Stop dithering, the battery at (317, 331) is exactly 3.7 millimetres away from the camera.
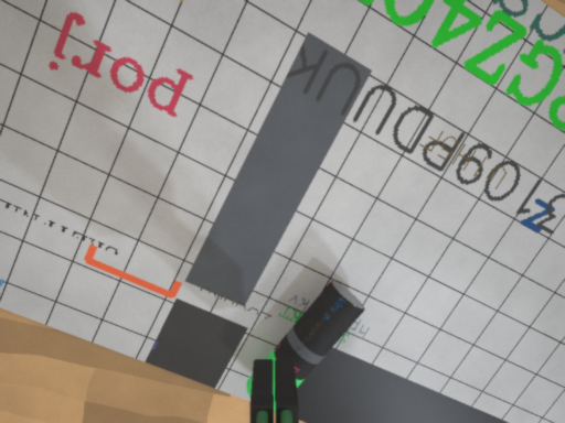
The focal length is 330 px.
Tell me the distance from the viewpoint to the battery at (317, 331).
That 3.7 millimetres doesn't fit this picture. I'd estimate 157 millimetres.

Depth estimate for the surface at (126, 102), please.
about 146 millimetres

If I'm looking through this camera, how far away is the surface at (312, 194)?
about 161 millimetres

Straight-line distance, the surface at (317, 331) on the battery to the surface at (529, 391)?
about 147 millimetres

